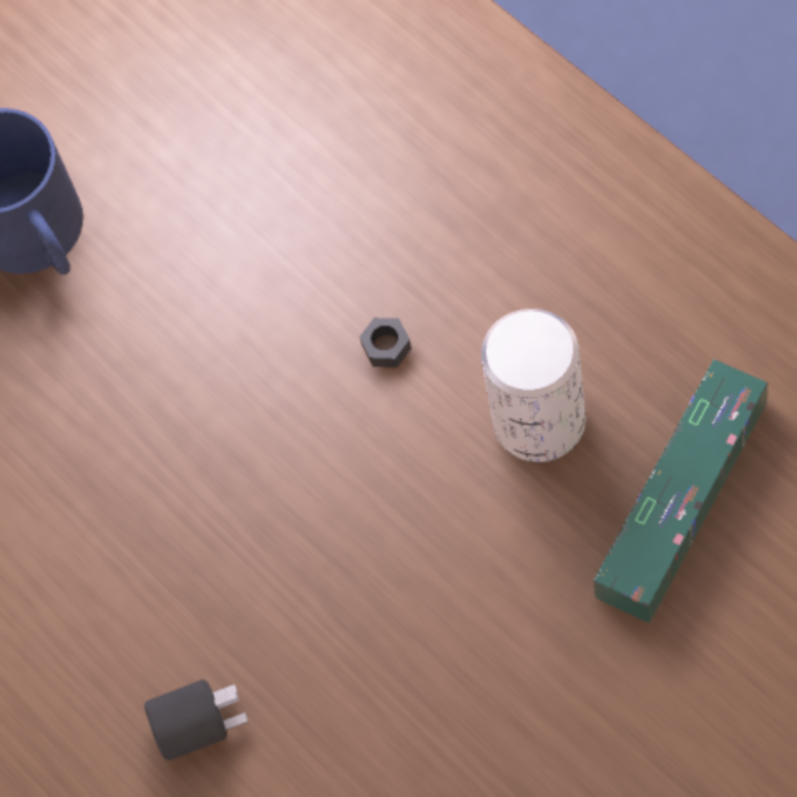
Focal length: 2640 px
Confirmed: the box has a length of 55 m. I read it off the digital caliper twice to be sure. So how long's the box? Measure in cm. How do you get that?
55 m can't be right, so I'll go by the picture.
Depth ≈ 182.6 cm
Edge pixels: (618, 608), (744, 372)
Apparent span = √((744 − 618)² + (608 − 372)²) = 268 px
Physical span = depth × apparent span / focal length = 182.6 × 268 / 2640 = 18.5 cm
